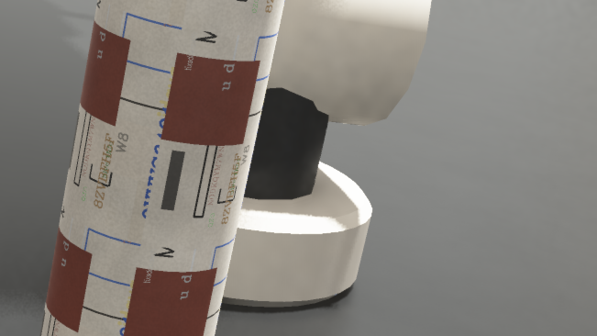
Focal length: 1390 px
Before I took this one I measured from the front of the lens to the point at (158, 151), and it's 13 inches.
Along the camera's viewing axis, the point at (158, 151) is 13 inches out.
